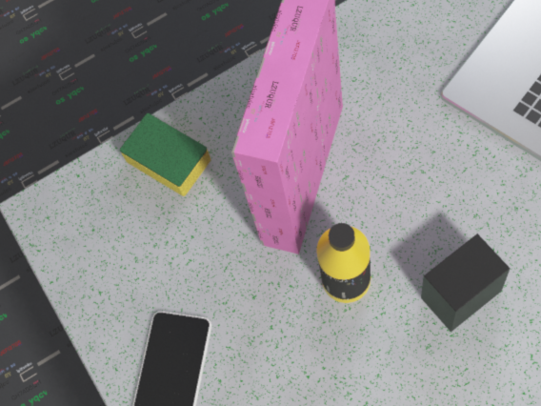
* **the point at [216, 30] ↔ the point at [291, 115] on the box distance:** 1.173 m
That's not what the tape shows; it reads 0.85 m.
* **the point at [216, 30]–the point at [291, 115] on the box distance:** 0.85 m
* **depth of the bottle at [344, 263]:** 0.85 m
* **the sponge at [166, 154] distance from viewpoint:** 0.978 m
